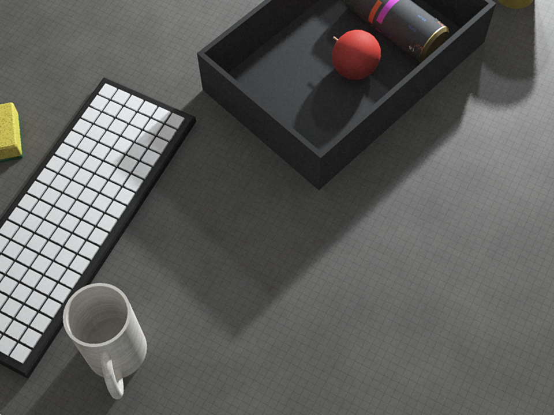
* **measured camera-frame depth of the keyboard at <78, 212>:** 102.6 cm.
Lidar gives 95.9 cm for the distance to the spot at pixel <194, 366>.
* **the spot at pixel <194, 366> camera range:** 95.9 cm.
